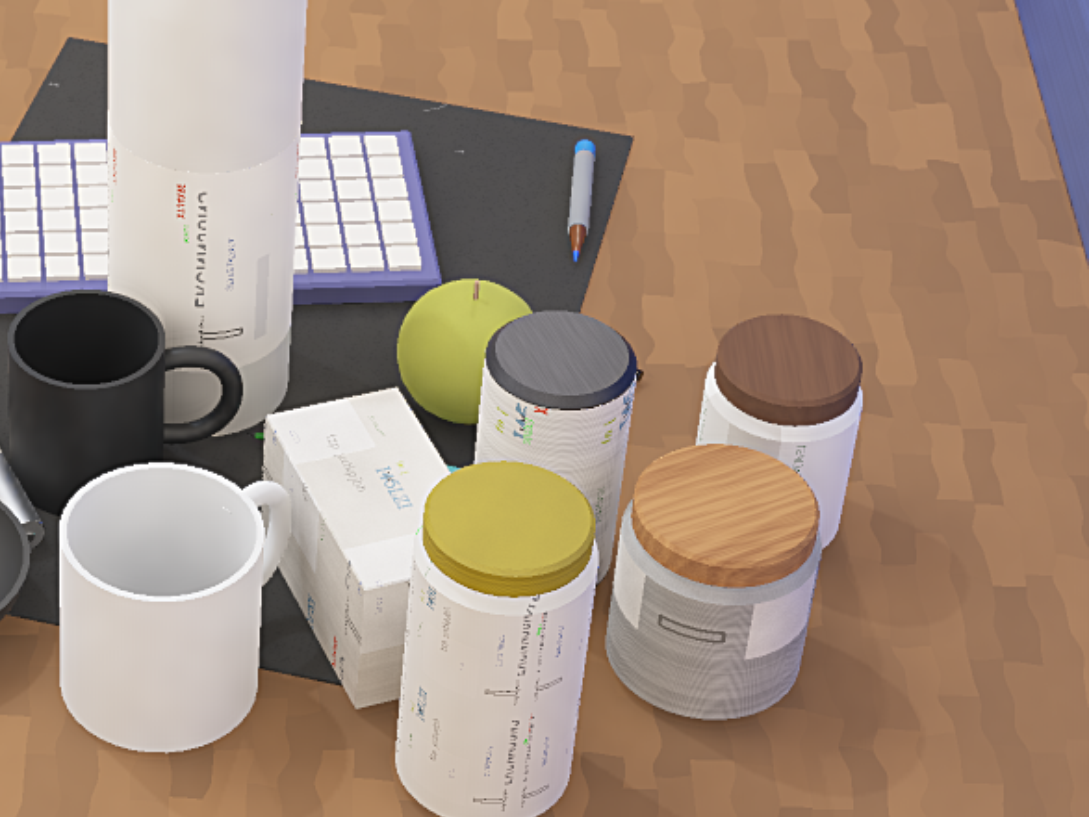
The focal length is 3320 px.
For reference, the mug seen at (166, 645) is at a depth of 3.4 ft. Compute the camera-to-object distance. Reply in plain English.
The depth is 3.4 ft.
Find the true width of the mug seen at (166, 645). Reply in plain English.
0.2 ft wide.
